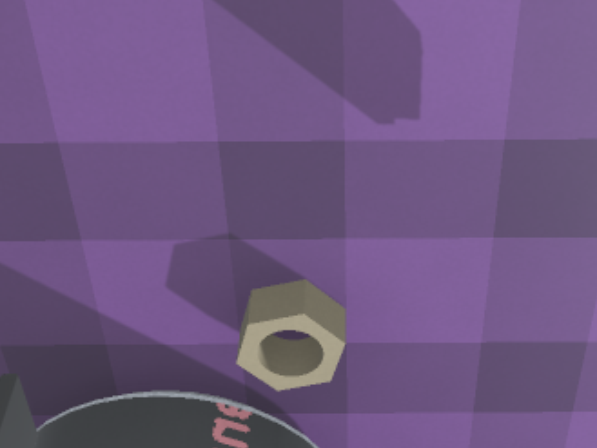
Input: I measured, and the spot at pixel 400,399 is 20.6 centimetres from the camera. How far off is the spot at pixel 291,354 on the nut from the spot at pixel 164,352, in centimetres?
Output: Approx. 2.7 cm.
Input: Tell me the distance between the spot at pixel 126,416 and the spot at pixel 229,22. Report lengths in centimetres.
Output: Approx. 8.7 cm.
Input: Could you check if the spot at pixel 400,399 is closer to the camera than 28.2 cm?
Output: Yep.
